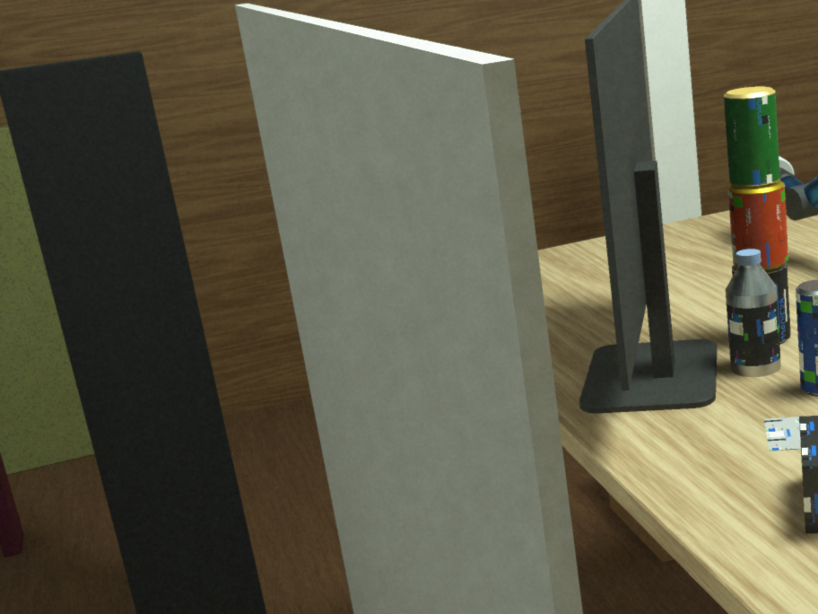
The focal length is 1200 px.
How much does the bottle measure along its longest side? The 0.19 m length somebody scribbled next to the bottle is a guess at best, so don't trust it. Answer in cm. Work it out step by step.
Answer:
Depth ≈ 150.6 cm
Endpoints: (748, 250), (756, 376)
Apparent span = sqrt((756 - 748)^2 + (376 - 250)^2) = 126 px
Actual span = depth * apparent span / focal length = 150.6 * 126 / 1200 = 15.8 cm
